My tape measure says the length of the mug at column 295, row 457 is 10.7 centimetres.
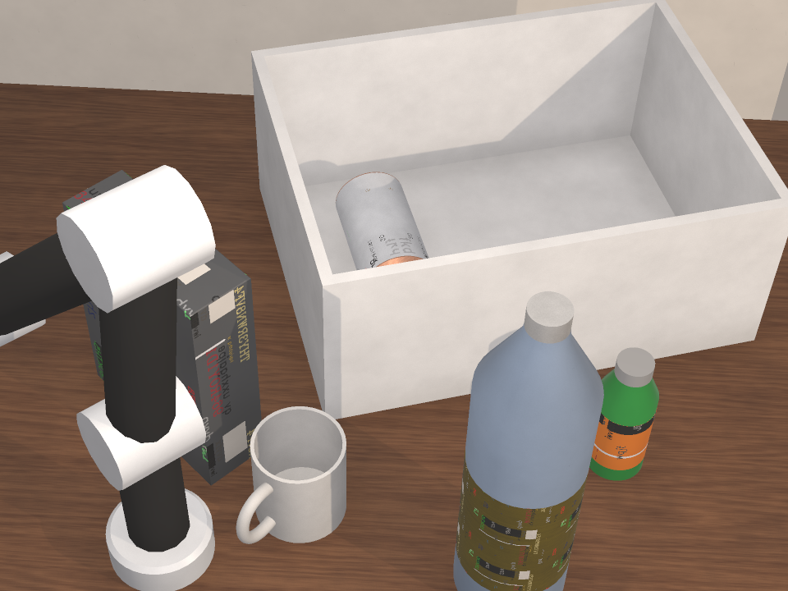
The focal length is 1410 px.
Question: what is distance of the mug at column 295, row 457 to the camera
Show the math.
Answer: True size = 10.7 cm (given)
Edge pixels: (291, 407), (291, 542)
Size in the image = 542 − 407 = 135 px
Distance = focal length × true size / size in the image = 1410 × 10.7 / 135 = 111.8 cm
